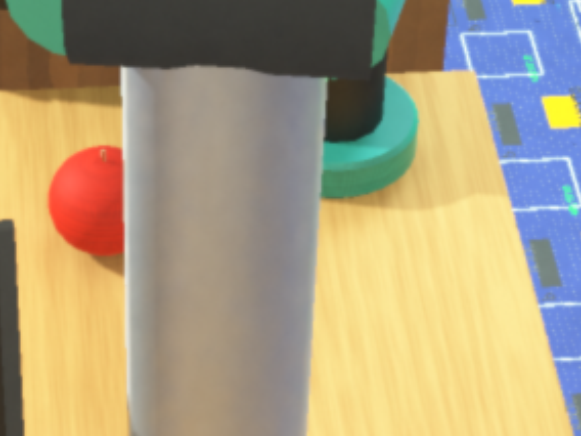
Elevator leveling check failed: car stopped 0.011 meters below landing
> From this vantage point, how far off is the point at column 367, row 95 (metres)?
Approx. 1.975 meters
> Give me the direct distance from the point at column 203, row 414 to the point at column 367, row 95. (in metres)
Approx. 0.914 meters
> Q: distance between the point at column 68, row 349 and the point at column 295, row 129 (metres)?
Approx. 0.9 meters
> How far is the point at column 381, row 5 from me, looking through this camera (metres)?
Approx. 1.879 meters
